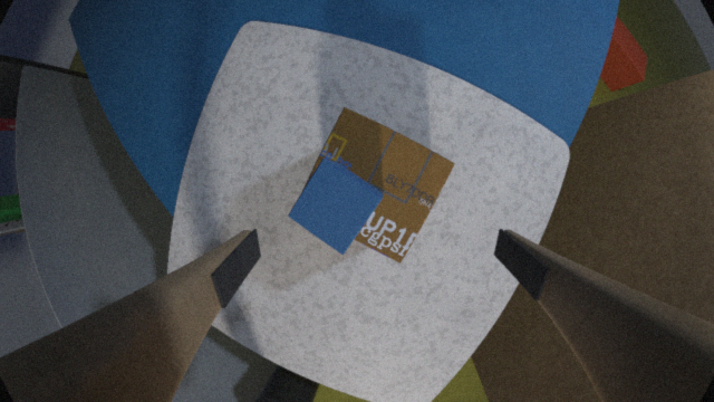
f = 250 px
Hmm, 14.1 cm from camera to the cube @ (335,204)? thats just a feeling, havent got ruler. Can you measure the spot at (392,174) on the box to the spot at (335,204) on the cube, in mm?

Approximately 48 millimetres

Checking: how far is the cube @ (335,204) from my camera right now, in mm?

Approximately 122 millimetres

